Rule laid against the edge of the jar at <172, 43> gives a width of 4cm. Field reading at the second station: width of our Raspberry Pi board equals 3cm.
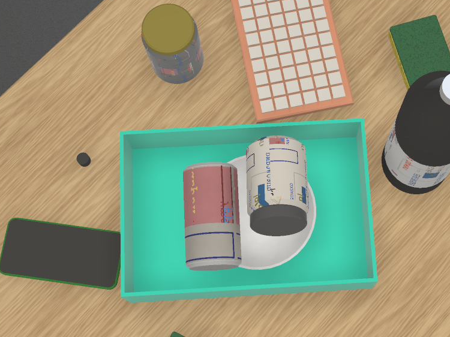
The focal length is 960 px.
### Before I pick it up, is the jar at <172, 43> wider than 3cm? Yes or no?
yes

